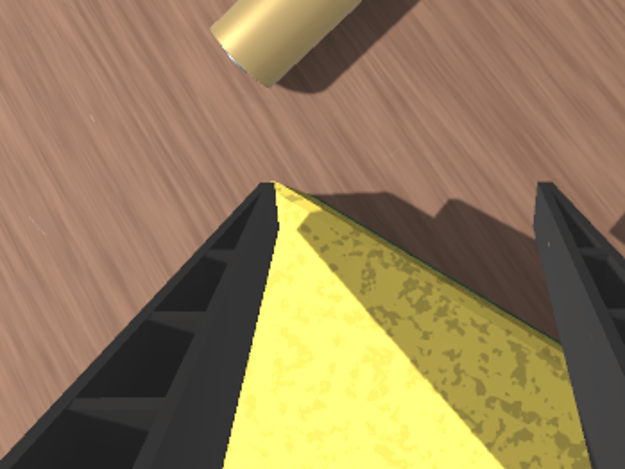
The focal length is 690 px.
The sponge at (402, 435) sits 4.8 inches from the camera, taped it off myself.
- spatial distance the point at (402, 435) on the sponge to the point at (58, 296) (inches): 3.7
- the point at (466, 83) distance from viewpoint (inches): 5.6
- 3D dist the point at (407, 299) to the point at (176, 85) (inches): 3.2
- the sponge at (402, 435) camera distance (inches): 4.8
